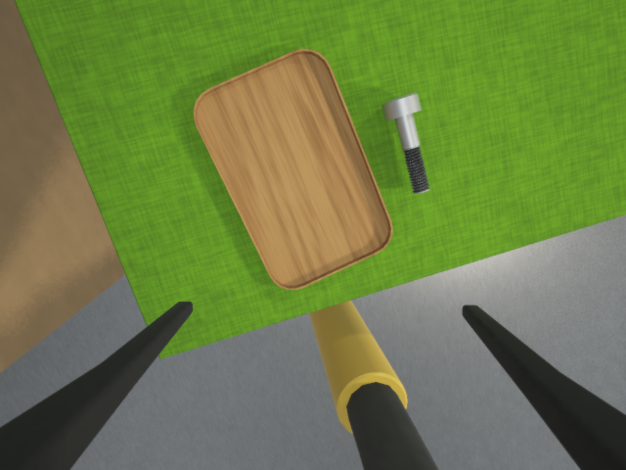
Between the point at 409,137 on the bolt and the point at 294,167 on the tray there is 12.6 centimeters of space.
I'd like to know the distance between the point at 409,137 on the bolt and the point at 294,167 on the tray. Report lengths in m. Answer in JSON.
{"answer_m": 0.126}
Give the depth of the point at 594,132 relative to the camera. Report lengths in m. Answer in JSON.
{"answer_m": 0.446}
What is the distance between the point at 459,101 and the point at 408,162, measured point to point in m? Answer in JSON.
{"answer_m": 0.096}
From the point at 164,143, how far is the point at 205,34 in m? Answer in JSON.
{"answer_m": 0.117}
